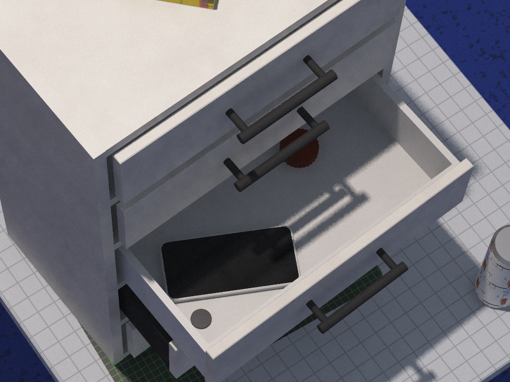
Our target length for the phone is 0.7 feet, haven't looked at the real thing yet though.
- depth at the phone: 6.2 feet
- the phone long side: 0.5 feet
